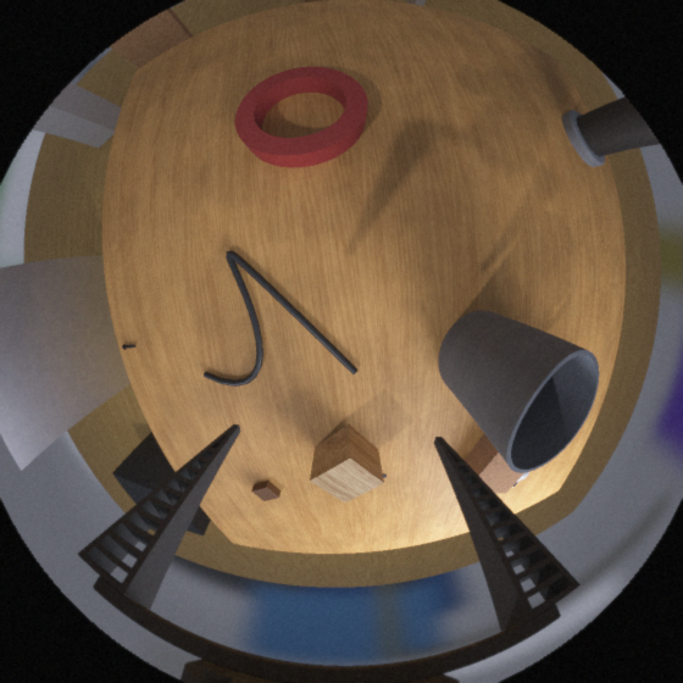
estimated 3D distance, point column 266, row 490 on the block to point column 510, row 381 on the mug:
285 mm
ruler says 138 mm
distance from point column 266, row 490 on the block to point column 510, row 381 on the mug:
138 mm
